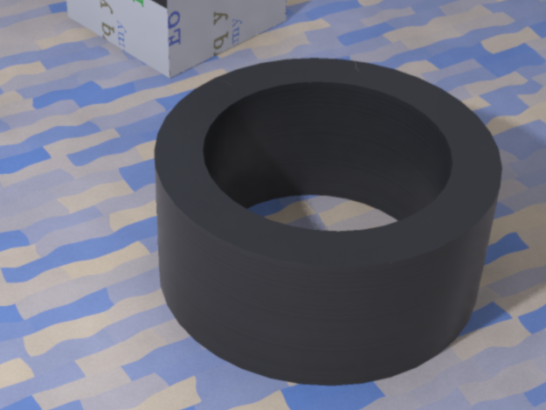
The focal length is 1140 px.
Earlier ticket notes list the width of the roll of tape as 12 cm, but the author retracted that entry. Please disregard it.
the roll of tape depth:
31 cm
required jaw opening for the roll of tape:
10 cm
